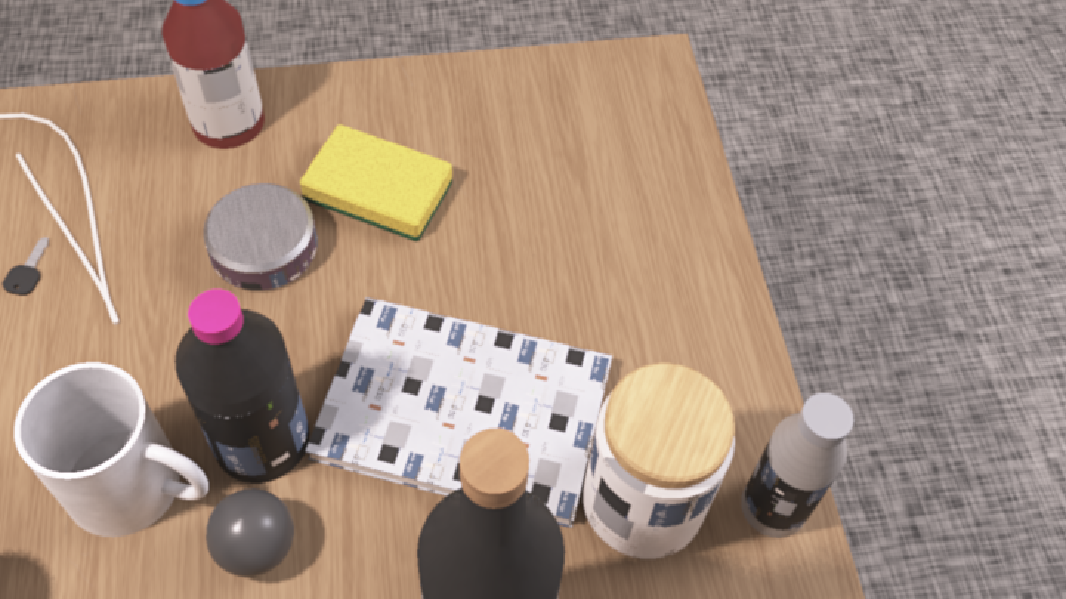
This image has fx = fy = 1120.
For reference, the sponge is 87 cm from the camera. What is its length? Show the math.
Distance = 87.0 cm (given)
Edges: (316, 159), (439, 204)
Span in the image = √((439 - 316)² + (204 - 159)²) = 131 px
True span = distance × span in the image / focal length = 87.0 × 131 / 1120 = 10.2 cm
